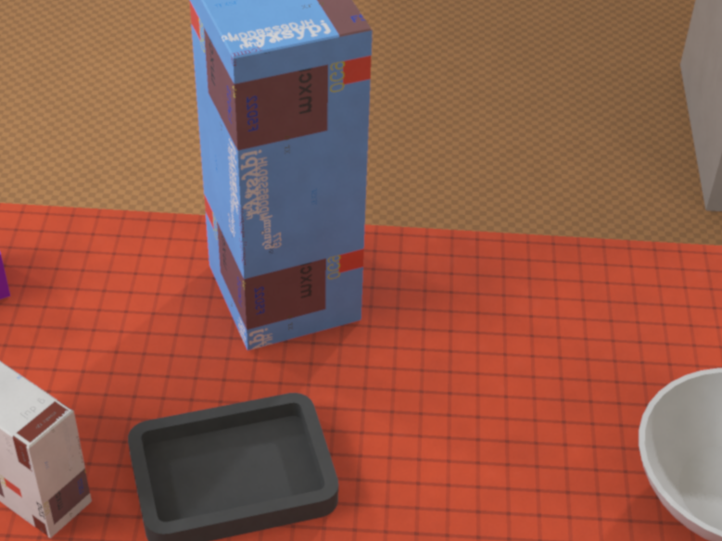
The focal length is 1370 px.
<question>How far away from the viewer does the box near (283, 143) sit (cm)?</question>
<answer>68.3</answer>
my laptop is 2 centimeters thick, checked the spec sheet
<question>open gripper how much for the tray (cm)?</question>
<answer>10</answer>
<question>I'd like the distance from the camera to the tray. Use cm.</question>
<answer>72</answer>
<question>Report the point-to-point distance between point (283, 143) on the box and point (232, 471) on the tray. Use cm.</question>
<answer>17.5</answer>
